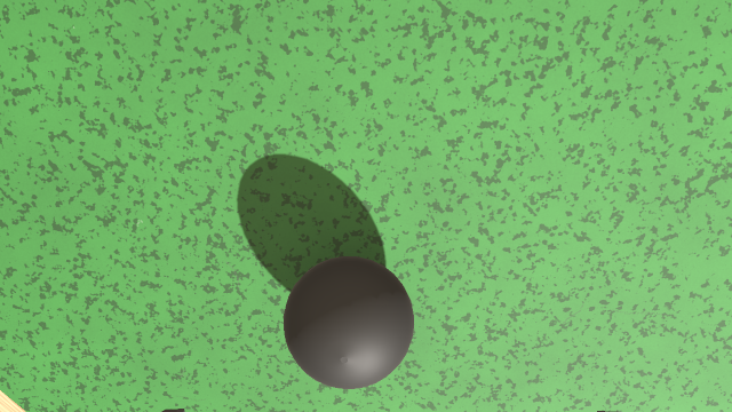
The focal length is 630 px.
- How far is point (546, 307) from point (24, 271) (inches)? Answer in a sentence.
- The distance from point (546, 307) to point (24, 271) is 9.2 inches.
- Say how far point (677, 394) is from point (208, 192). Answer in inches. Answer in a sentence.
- The segment joining point (677, 394) and point (208, 192) has a length of 9.1 inches.
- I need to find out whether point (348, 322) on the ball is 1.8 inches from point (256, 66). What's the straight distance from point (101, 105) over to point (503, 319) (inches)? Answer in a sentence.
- A string stretched from point (101, 105) to point (503, 319) would measure 7.6 inches.
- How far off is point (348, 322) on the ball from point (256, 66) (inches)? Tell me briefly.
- Straight-line distance, point (348, 322) on the ball to point (256, 66): 4.1 inches.
